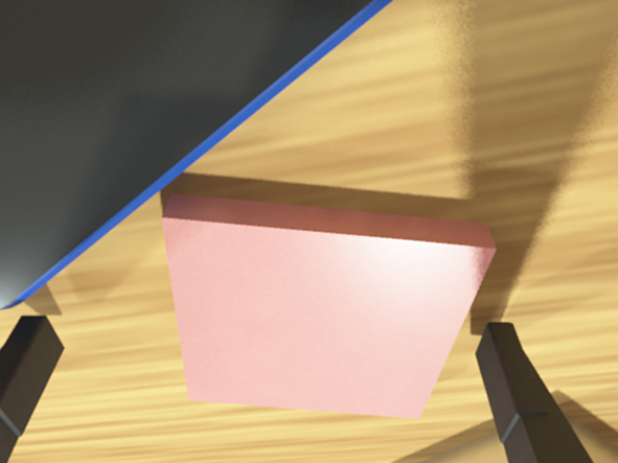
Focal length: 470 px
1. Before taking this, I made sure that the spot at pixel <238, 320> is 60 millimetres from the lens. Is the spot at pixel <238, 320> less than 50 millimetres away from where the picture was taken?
no
